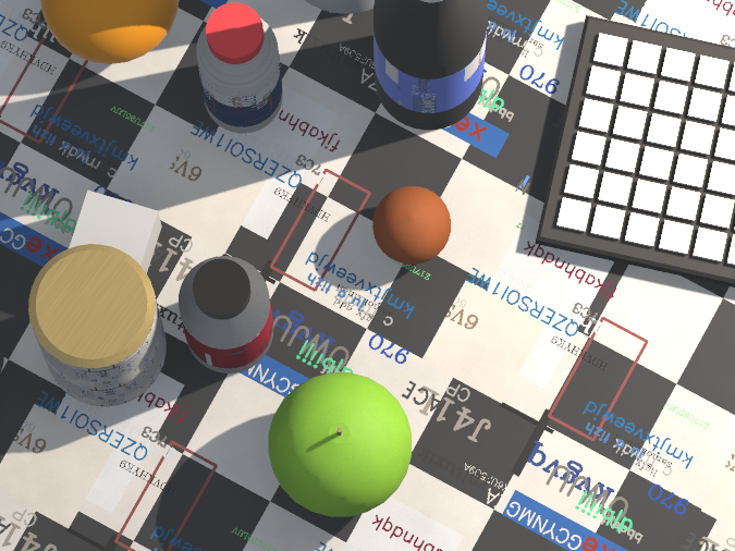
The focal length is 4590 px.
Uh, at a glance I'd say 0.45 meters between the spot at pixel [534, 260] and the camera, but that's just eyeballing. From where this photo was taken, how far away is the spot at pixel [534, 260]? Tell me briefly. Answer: It's roughly 2.51 meters from the lens.
